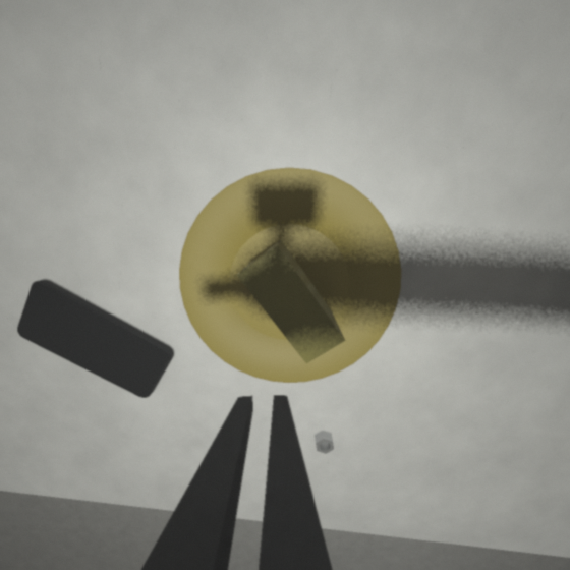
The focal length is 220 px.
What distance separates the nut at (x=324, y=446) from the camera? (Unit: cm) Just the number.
25
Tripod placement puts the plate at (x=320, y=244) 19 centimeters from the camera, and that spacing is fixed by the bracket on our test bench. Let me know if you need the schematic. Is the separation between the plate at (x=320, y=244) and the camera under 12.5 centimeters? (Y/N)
N
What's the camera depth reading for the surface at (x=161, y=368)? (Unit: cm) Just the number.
22.3
